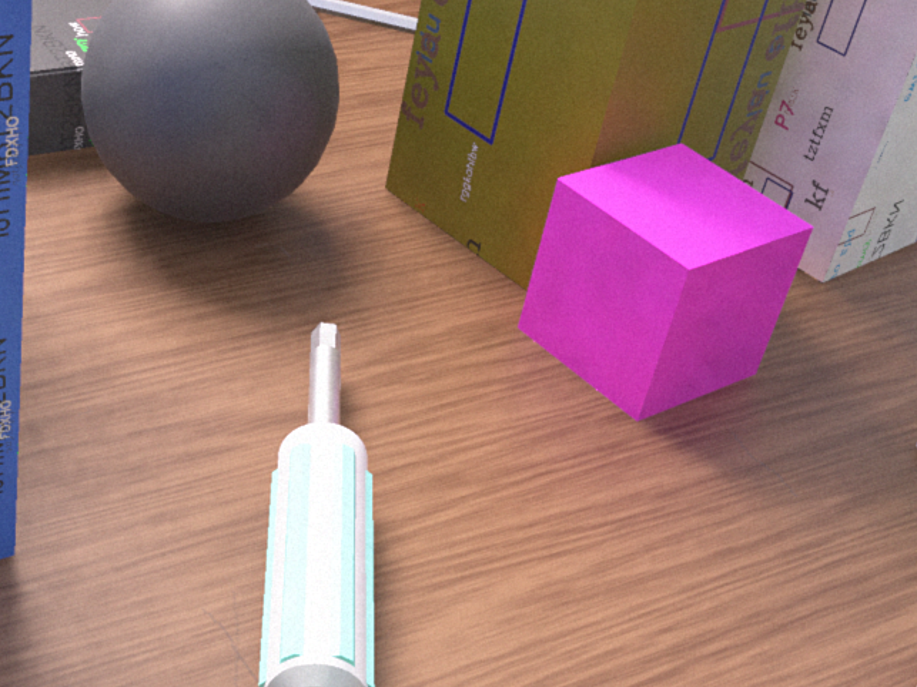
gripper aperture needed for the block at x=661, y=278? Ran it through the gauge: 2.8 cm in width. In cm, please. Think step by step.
True size ≈ 2.8 cm (given)
So the width is 2.8 cm.
